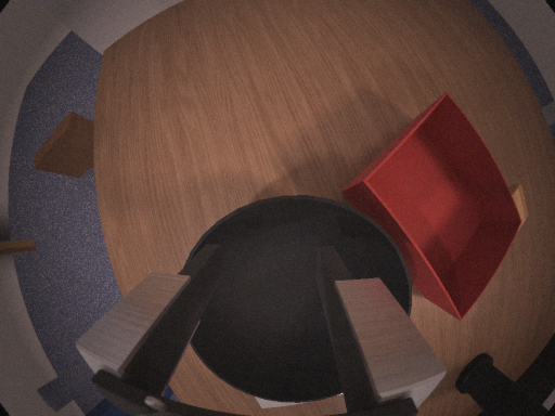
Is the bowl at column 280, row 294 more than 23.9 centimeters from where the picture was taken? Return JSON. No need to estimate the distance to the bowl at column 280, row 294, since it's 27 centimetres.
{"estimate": true}

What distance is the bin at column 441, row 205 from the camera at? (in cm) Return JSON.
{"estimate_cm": 25.6}

